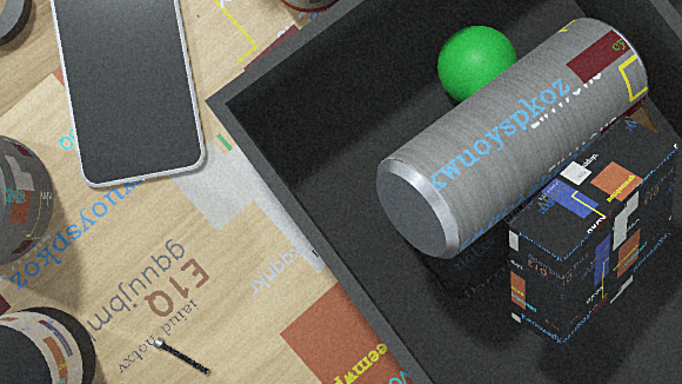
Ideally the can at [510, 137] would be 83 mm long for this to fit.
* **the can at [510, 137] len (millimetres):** 140
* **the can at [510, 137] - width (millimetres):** 51
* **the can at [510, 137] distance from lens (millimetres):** 600
